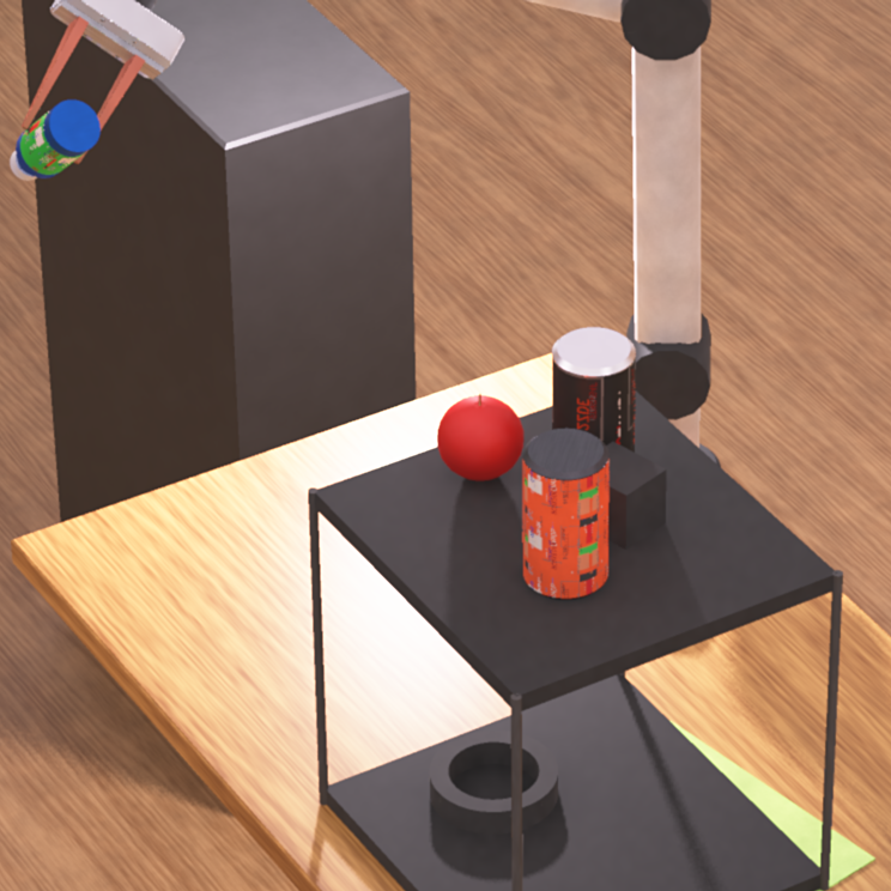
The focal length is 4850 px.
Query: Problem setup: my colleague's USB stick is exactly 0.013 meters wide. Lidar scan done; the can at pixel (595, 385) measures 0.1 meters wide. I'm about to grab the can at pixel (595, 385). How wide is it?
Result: 0.1 meters.
